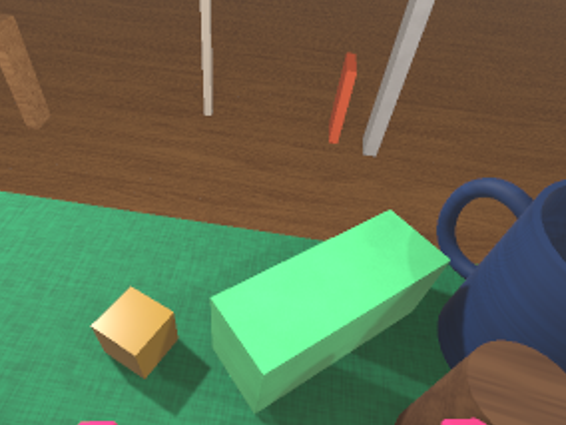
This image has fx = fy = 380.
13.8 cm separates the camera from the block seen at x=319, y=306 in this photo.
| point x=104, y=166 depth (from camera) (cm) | 124.2 |
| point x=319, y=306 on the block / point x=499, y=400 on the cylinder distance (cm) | 5.9 |
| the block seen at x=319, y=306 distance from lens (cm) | 13.8 |
